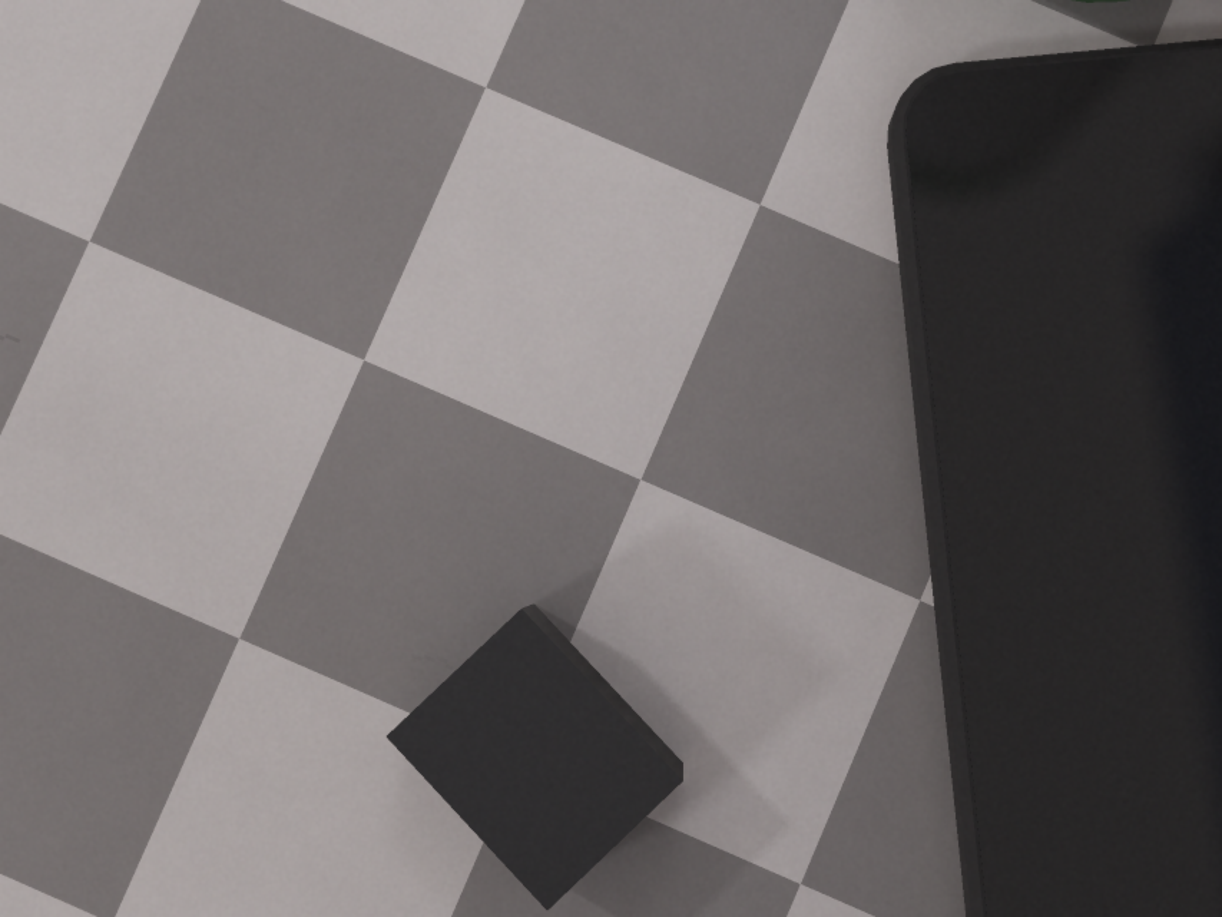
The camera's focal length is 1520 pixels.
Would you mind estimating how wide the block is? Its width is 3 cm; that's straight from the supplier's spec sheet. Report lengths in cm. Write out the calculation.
Real size = 3.0 cm (as stated)
So the width is 3.0 cm.
